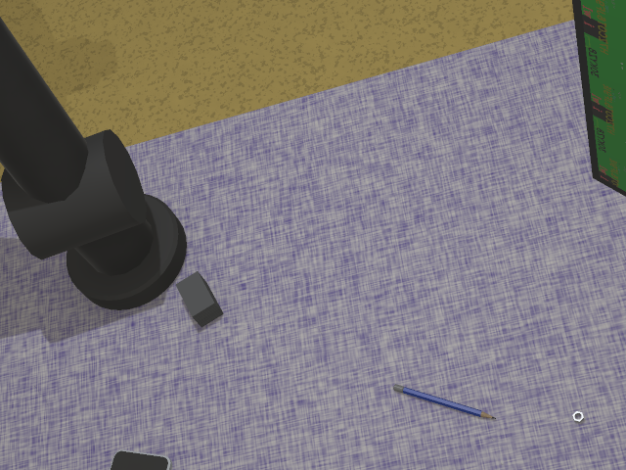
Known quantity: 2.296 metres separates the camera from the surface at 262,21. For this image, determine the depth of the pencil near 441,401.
0.953 metres
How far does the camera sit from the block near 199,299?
1.048 metres
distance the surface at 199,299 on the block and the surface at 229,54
1.306 metres
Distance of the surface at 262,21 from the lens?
2.296 metres
